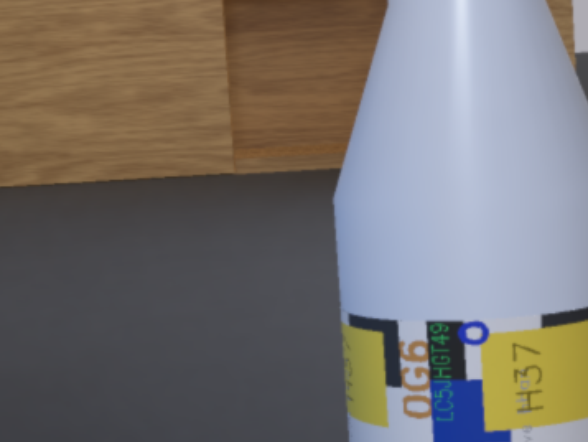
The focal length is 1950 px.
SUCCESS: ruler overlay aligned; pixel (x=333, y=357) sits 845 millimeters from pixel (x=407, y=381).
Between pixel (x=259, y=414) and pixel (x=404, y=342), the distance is 670 millimeters.
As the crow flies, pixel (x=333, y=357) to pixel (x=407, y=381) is 845 millimeters.
